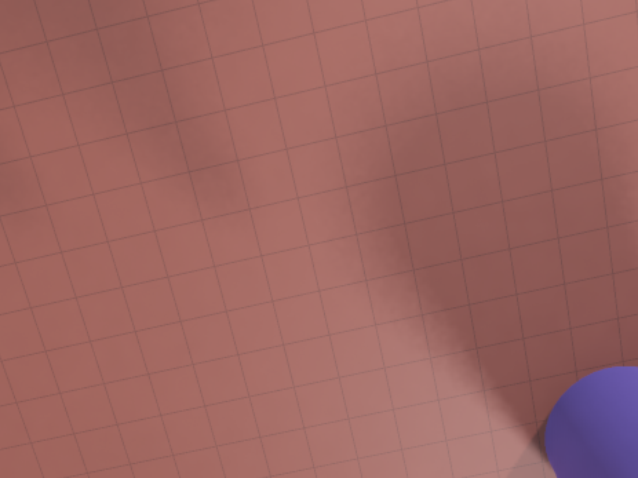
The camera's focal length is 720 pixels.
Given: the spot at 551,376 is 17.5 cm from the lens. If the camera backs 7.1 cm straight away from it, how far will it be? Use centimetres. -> 24.6
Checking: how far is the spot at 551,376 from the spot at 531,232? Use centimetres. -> 3.6
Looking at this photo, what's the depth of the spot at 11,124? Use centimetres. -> 15.8
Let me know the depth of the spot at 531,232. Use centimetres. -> 16.7
